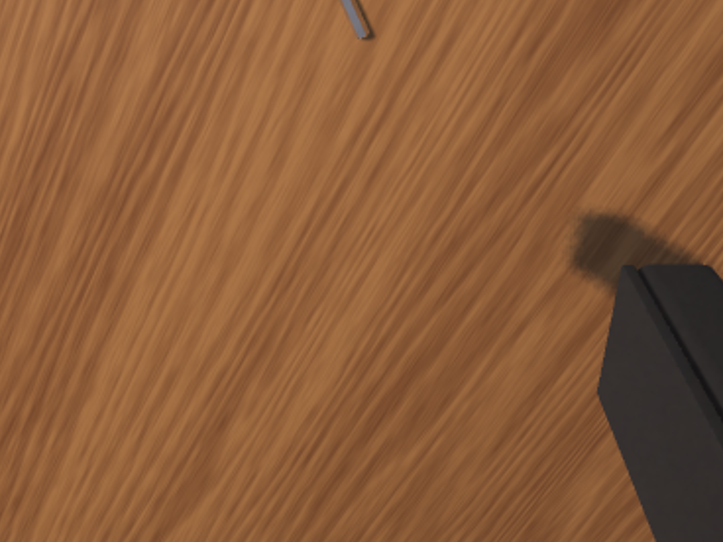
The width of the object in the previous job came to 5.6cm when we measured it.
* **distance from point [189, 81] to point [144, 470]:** 15.4cm
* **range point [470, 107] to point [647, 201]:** 6.3cm
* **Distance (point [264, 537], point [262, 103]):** 17.8cm
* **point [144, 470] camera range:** 31.8cm
